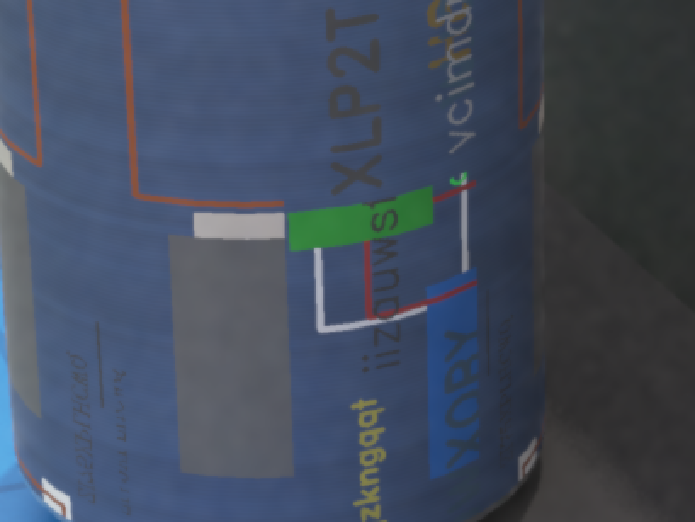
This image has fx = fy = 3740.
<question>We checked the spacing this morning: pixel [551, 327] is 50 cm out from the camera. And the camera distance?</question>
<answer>That's 50 cm.</answer>
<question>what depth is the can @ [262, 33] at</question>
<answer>Depth: 41 cm.</answer>
